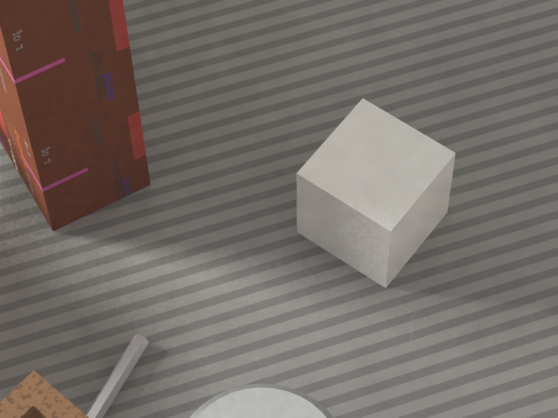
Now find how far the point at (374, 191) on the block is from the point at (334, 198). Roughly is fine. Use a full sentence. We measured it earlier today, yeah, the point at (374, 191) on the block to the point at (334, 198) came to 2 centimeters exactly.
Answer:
The point at (374, 191) on the block and the point at (334, 198) are 2 centimeters apart.
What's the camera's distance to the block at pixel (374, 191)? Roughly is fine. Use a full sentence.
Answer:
Along the camera's viewing axis, the block at pixel (374, 191) is 80 centimeters out.
